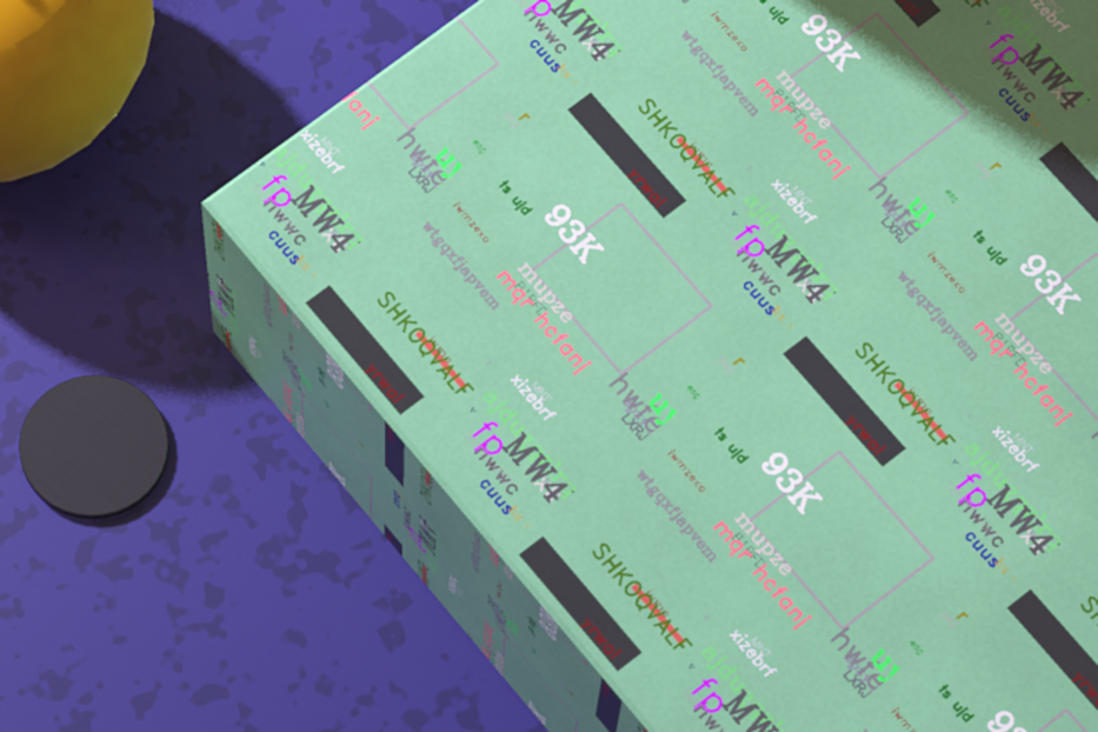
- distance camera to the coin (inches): 29.5
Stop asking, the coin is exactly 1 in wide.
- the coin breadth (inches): 1
